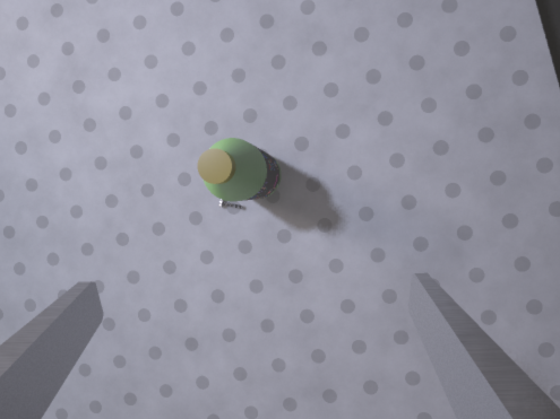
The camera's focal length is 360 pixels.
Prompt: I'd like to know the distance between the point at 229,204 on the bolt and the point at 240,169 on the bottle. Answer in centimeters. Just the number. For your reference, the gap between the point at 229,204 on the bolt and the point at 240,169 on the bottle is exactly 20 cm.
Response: 20

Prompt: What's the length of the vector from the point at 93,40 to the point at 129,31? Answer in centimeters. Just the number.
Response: 6.7

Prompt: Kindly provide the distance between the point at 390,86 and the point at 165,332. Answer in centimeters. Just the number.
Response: 55.4

